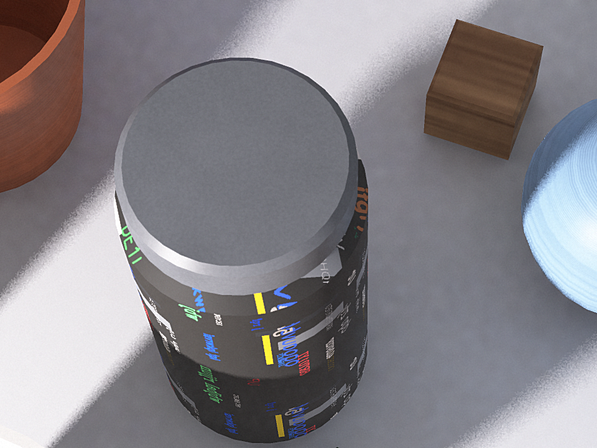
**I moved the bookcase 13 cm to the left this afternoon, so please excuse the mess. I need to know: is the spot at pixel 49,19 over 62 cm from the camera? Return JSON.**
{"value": false}

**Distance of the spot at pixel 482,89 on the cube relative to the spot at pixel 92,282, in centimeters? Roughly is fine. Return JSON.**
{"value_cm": 13}

